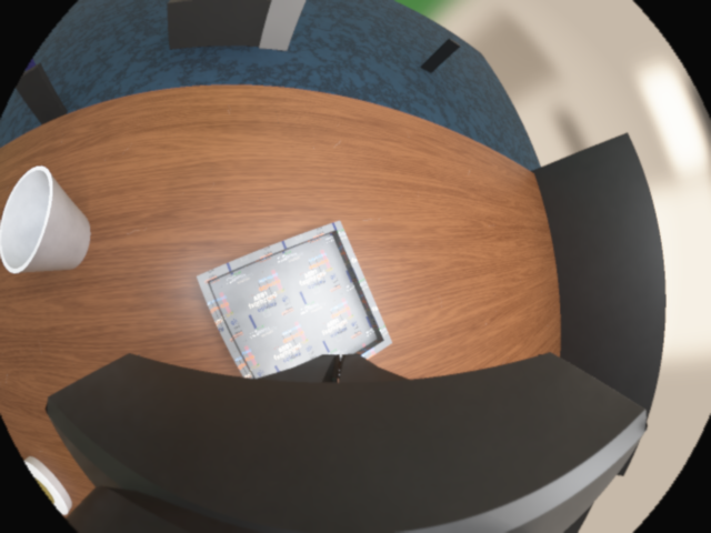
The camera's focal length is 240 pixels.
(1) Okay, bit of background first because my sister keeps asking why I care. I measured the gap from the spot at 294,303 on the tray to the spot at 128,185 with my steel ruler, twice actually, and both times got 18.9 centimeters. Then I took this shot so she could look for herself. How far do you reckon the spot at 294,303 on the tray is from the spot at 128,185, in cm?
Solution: 18.9 cm
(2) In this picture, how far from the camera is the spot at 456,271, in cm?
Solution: 27.8 cm
